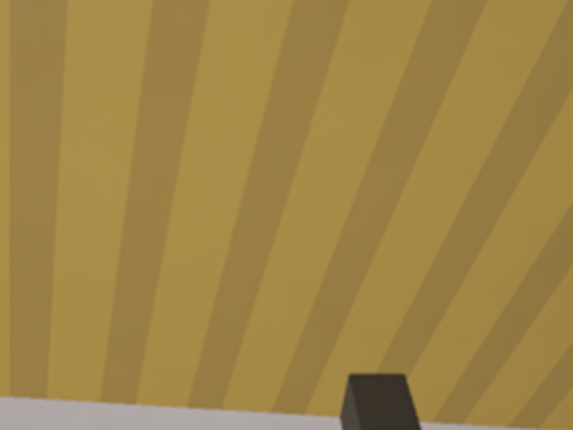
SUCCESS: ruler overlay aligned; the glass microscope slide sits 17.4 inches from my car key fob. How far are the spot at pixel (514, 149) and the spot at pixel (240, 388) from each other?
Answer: It's about 4.3 inches.
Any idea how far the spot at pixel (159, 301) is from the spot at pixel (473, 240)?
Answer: Straight line: 3.4 inches.
